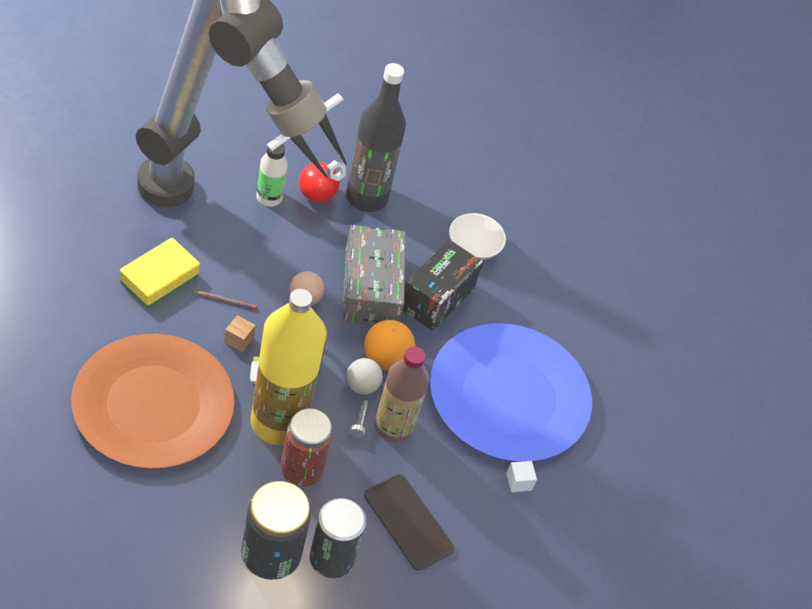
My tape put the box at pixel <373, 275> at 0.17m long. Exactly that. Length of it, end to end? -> 0.17m
